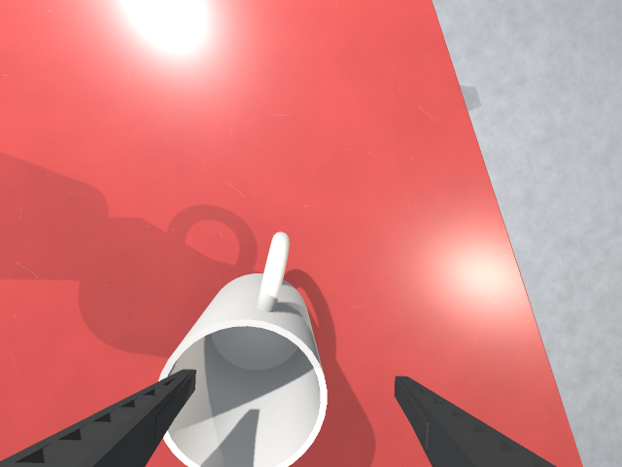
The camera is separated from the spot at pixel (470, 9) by 1.15 m.
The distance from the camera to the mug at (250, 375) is 0.23 m.
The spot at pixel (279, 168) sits 0.23 m from the camera.
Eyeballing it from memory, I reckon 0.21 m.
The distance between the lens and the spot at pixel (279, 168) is 0.23 m.
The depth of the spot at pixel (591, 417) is 1.33 m.
